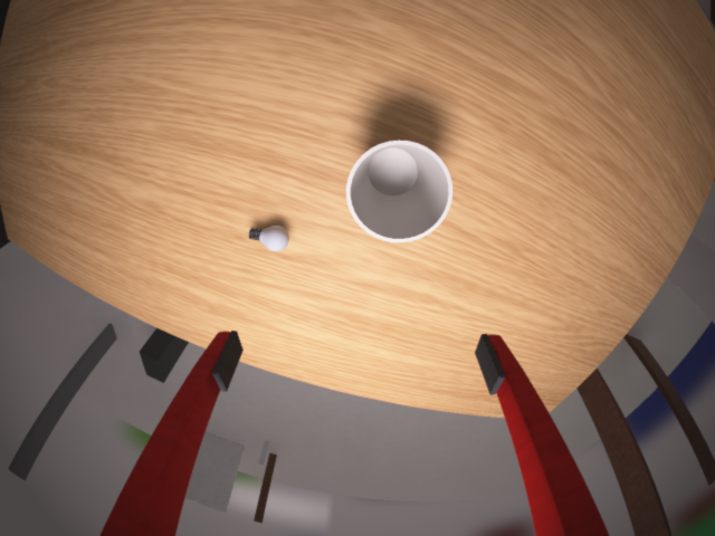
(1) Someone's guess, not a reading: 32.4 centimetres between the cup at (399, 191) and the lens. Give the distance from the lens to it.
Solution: 28.9 centimetres.
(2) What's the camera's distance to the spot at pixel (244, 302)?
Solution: 37.9 centimetres.
